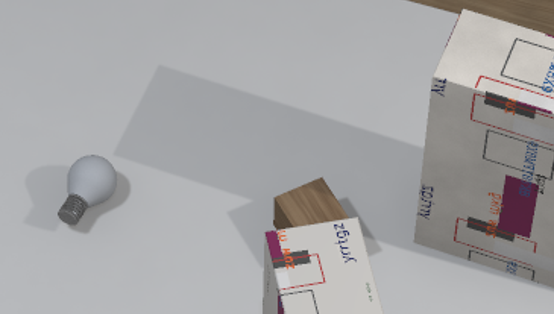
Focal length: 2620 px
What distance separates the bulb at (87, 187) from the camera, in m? 1.9 meters
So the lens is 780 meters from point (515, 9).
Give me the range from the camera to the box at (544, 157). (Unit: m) 1.8 meters
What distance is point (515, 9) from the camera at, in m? About 3.2 meters, going by the photo. Is 780 meters a typo?
